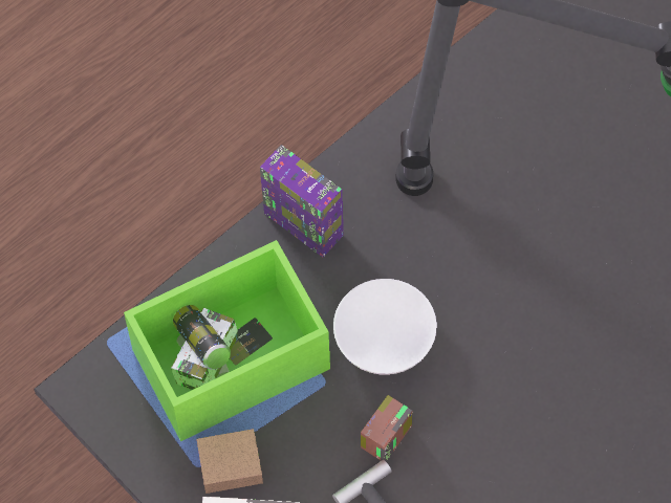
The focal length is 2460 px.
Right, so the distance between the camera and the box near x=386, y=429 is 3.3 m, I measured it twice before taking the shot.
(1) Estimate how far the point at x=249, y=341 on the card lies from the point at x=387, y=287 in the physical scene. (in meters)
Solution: I get 0.2 m.
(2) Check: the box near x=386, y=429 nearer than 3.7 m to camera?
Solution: Yes.
